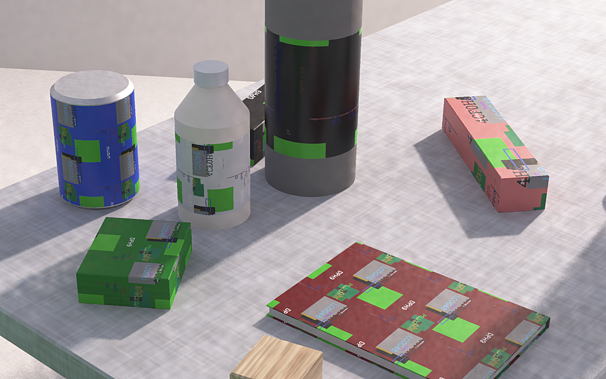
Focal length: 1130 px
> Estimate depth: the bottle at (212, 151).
37.9 in
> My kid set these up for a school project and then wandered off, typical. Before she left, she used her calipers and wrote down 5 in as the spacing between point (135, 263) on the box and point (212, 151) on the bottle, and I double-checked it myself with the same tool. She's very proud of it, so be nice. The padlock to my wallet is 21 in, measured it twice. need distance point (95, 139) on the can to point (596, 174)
19.1 in
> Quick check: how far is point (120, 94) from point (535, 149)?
17 in
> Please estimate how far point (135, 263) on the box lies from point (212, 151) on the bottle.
5 in
